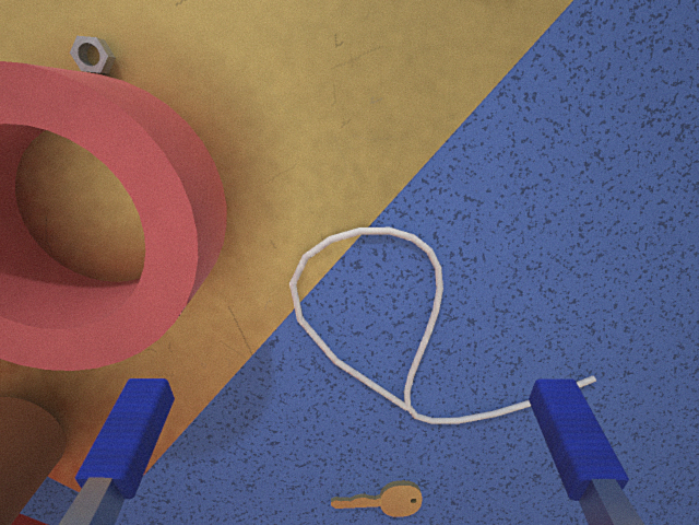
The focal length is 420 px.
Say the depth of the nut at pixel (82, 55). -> ~172 millimeters
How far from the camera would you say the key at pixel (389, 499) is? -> ~264 millimeters
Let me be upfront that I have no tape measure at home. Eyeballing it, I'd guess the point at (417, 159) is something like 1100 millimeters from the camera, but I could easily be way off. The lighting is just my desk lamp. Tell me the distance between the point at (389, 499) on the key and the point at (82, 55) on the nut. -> ~282 millimeters
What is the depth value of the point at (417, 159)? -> ~197 millimeters
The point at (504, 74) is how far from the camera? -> ~186 millimeters
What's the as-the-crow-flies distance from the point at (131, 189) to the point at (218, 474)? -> ~186 millimeters
